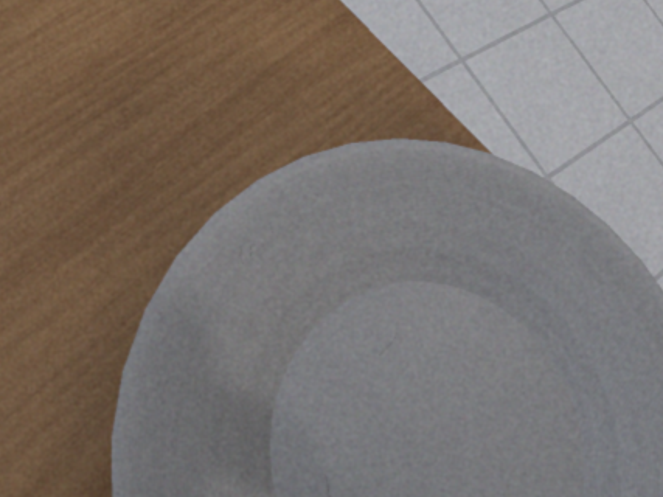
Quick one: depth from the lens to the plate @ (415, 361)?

About 16.2 cm

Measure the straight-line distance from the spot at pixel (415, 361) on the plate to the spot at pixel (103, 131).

About 9.7 cm

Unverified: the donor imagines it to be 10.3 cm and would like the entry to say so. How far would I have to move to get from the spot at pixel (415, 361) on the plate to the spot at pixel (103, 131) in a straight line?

About 9.7 cm

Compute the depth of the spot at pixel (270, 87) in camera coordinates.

About 18.4 cm

